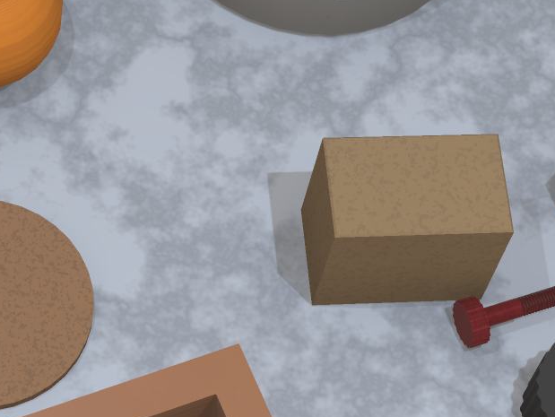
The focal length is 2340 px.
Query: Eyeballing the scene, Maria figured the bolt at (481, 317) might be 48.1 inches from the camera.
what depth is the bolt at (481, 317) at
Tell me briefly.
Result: 35.6 inches from the camera.
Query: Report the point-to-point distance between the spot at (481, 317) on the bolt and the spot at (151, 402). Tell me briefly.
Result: roughly 10.9 inches
